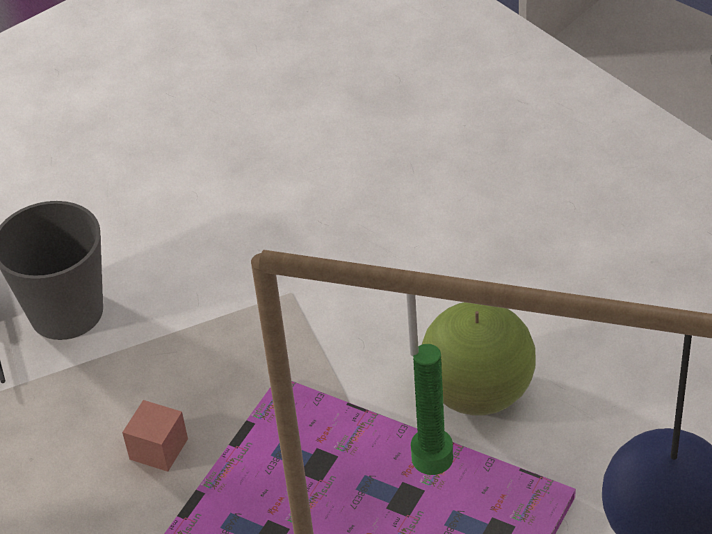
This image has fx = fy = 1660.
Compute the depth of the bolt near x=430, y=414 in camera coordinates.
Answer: 707 mm
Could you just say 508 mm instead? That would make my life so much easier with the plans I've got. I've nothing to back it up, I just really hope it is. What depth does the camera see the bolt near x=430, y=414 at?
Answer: 707 mm
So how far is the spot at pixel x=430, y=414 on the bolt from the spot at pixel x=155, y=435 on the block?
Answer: 507 mm
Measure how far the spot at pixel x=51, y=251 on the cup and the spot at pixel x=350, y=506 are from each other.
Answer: 335 mm
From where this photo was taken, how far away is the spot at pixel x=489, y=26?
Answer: 1531 mm
